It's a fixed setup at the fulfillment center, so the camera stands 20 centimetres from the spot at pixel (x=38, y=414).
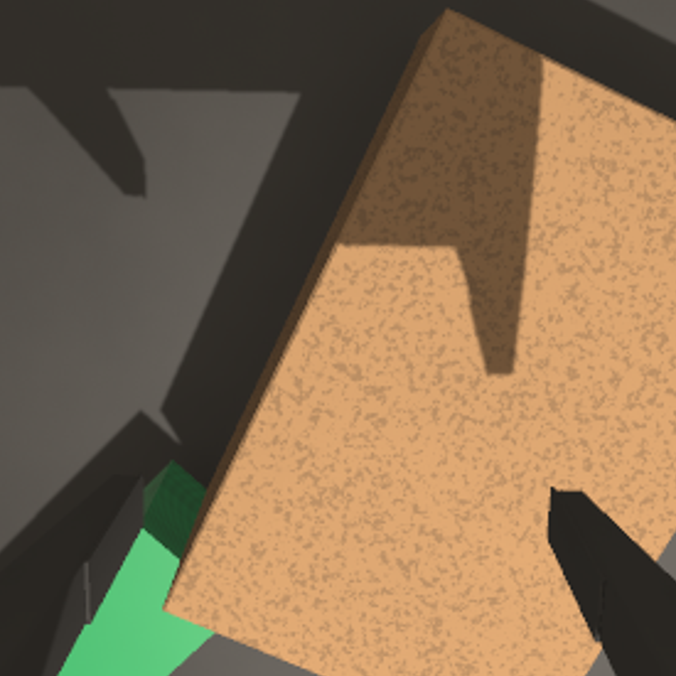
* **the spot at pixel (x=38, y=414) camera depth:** 20 centimetres
